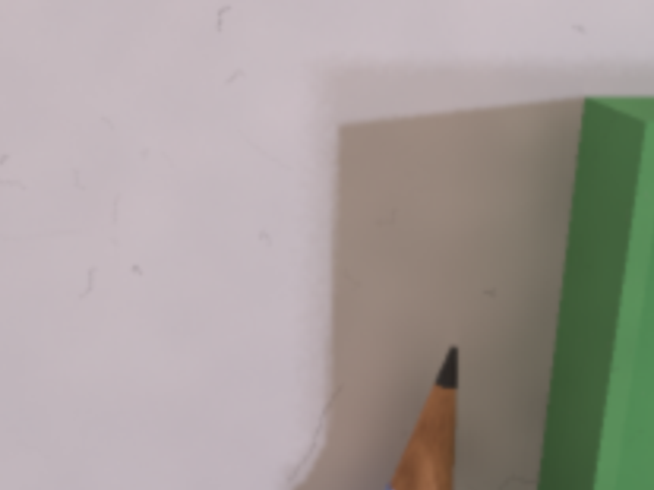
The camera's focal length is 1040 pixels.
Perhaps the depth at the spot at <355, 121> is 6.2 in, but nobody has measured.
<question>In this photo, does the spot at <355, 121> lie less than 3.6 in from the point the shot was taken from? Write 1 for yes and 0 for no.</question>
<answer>0</answer>
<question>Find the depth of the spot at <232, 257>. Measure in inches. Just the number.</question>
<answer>5.8</answer>
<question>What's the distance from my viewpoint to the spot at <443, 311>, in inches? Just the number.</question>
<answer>6</answer>
